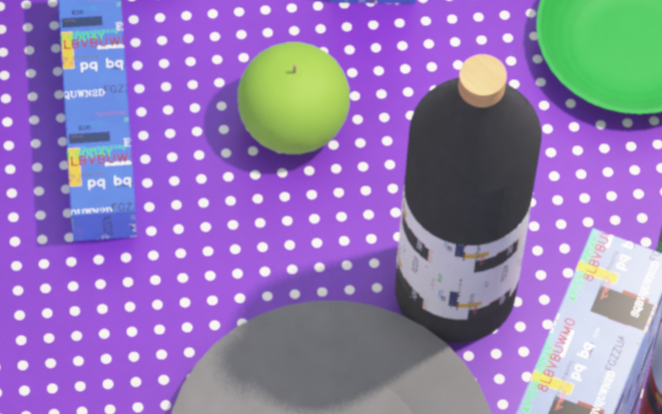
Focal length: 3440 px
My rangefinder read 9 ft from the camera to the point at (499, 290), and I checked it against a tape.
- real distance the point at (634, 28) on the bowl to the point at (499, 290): 1.1 ft.
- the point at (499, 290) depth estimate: 9 ft.
